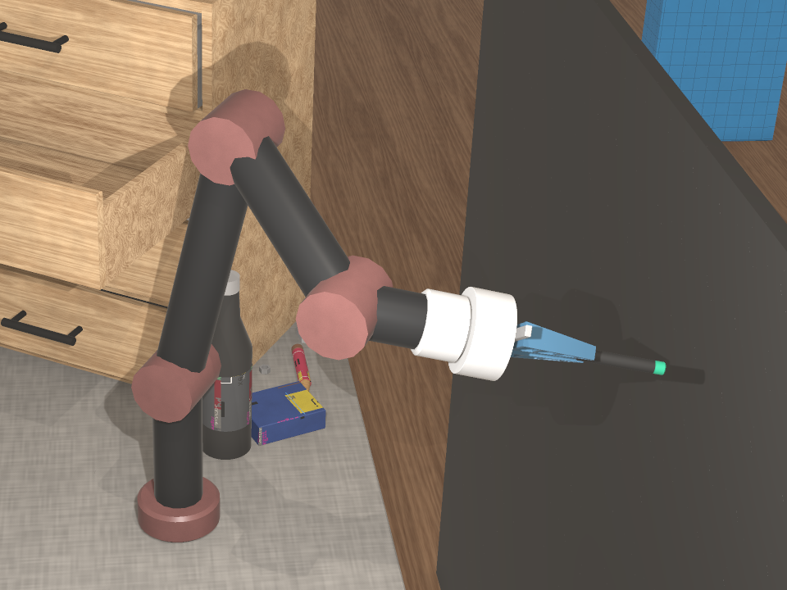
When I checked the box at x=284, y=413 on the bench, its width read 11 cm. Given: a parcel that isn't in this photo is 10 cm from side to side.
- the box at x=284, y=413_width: 11 cm
